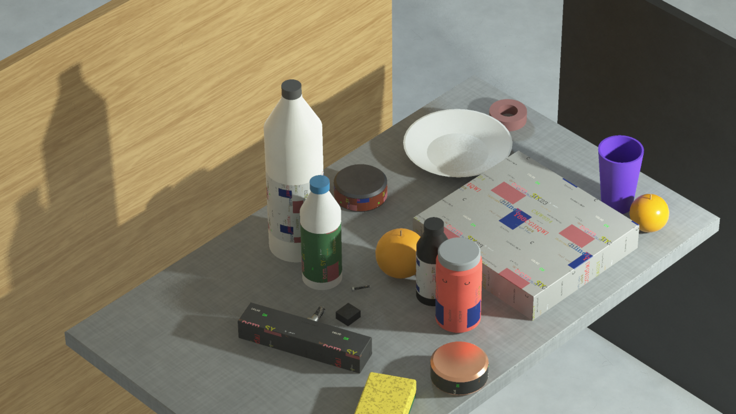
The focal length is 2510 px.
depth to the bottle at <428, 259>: 3.7 meters
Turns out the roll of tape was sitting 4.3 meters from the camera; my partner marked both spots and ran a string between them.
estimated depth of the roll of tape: 4.3 meters
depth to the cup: 4 meters
